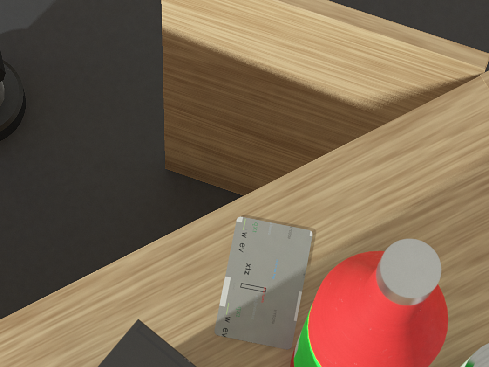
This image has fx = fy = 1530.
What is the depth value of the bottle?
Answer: ~79.4 centimeters
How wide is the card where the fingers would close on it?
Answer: ~5.4 centimeters
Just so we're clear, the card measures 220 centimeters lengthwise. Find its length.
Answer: That 220 centimeters doesn't fit this picture. I'd estimate 8.6 centimeters.
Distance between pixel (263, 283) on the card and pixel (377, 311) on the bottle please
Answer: ~26.5 centimeters
